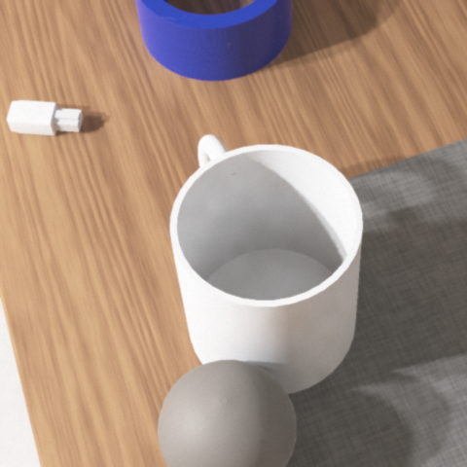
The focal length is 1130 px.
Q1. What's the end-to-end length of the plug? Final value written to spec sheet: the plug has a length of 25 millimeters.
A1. 25 millimeters

